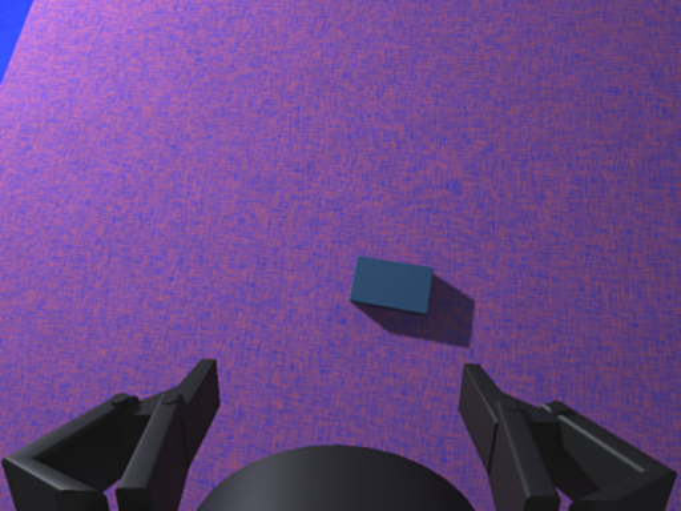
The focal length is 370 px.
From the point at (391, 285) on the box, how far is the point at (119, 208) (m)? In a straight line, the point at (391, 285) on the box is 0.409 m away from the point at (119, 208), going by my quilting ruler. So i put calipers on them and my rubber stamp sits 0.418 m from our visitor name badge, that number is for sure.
It's 0.409 m, as stated.
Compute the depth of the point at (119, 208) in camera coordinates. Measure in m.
0.54 m from the camera.
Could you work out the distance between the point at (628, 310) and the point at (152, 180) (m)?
0.633 m
